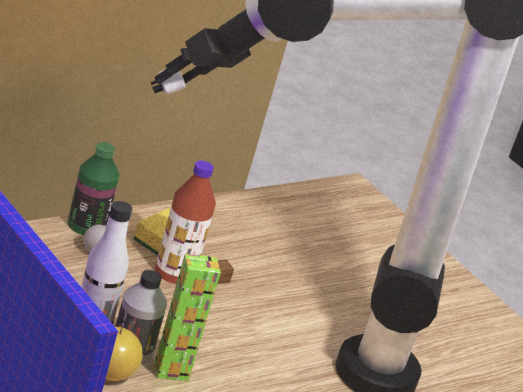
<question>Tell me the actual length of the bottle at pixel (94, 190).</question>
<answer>16 cm</answer>
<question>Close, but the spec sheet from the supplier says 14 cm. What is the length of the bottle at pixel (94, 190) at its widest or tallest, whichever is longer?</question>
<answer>14 cm</answer>
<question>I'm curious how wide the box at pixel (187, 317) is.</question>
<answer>5 cm</answer>
